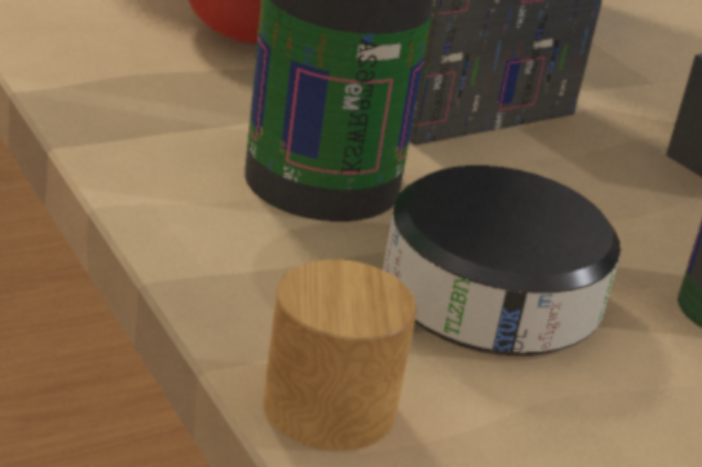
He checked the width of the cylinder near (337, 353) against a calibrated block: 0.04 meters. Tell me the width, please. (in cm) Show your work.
Real size = 4.0 cm (your figure)
Answer: 4.0 cm
